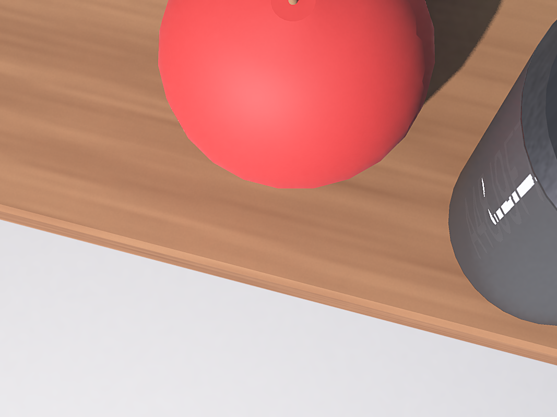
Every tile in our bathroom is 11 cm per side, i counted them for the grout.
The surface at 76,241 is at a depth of 114 cm.
